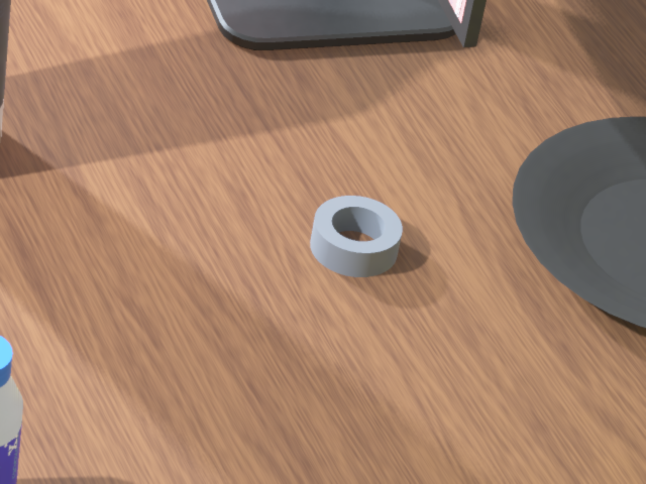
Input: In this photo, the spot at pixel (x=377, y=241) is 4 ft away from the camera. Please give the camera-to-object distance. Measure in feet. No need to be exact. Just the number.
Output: 4
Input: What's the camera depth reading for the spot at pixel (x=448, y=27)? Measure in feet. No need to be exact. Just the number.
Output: 5
